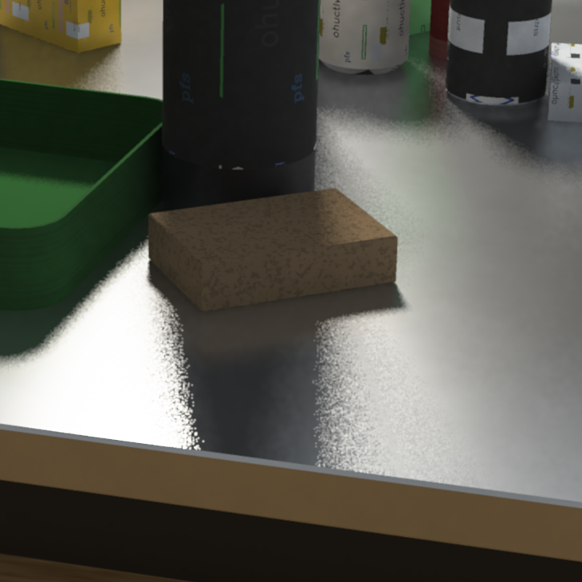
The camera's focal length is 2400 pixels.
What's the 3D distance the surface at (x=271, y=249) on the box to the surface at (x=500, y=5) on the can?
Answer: approximately 1.1 ft
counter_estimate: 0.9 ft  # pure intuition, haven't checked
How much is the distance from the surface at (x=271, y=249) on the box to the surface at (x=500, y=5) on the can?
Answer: approximately 1.1 ft
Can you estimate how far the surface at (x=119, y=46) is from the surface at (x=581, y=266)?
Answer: approximately 1.5 ft
